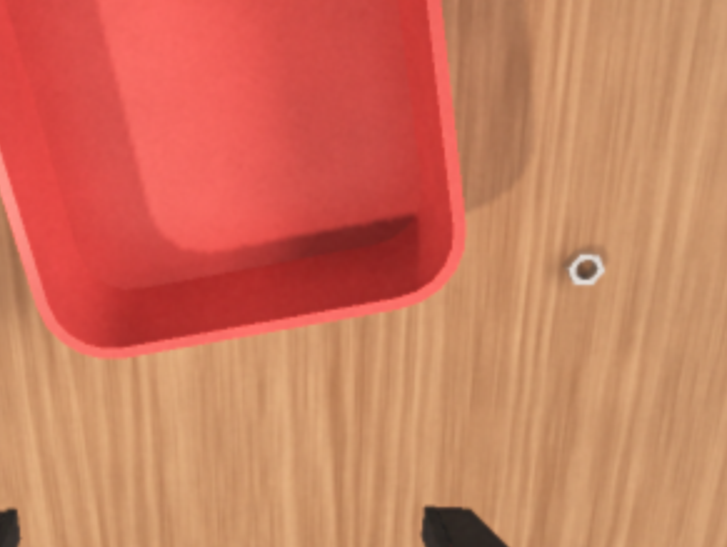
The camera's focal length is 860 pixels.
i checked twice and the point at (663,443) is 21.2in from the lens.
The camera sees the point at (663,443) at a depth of 21.2in.
